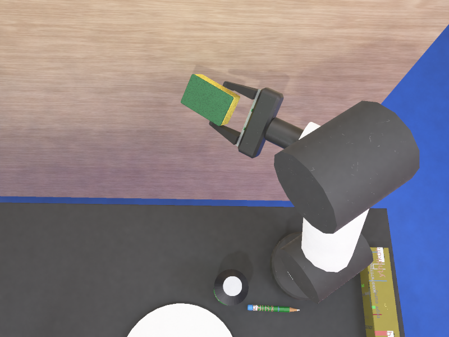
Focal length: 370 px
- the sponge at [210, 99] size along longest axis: 9.2 centimetres
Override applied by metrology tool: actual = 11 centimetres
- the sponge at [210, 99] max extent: 11 centimetres
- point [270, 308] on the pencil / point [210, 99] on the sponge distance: 48.5 centimetres
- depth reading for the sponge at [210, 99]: 76.2 centimetres
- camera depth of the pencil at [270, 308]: 84.5 centimetres
